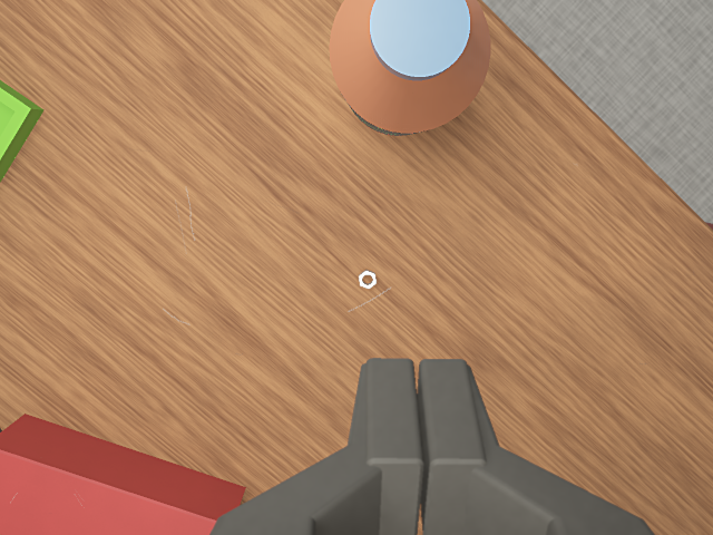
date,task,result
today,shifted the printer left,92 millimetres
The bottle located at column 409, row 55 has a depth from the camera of 204 millimetres.
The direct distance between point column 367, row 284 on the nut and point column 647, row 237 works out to 168 millimetres.
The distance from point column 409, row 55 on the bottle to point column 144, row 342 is 278 millimetres.
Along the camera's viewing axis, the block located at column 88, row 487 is 383 millimetres out.
